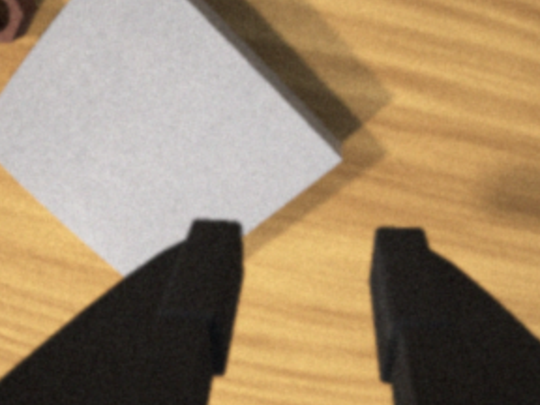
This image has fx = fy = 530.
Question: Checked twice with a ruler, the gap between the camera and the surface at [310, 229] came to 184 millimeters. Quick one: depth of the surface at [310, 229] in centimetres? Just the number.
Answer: 18.4

